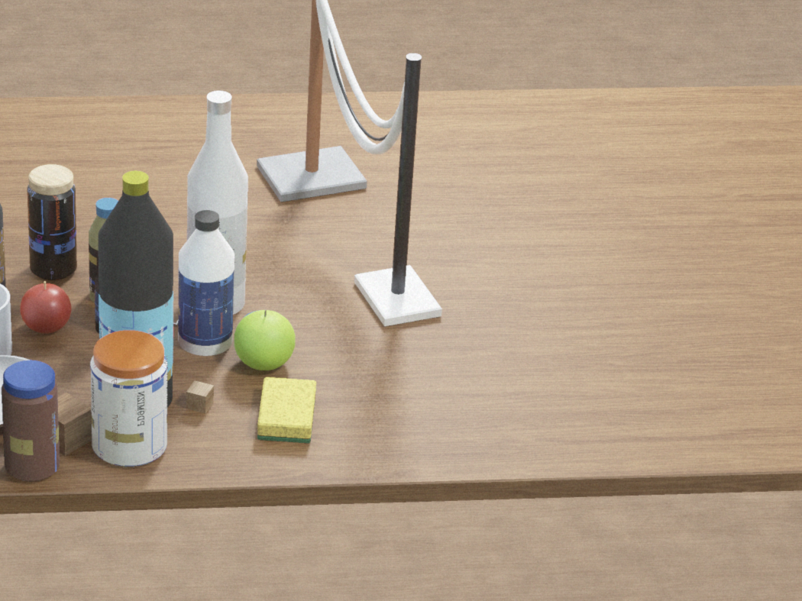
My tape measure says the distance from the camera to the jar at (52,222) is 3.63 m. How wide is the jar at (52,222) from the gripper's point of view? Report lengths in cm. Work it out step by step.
Depth ~ 363.0 cm (given)
Edge pixels: (28, 222), (76, 221)
Apparent size = sqrt((76 - 28)**2 + (222 - 221)**2) = 48 px
Focal length ~ 2380 px
Physical size = depth * apparent size / focal length = 363.0 * 48 / 2380 = 7.3 cm
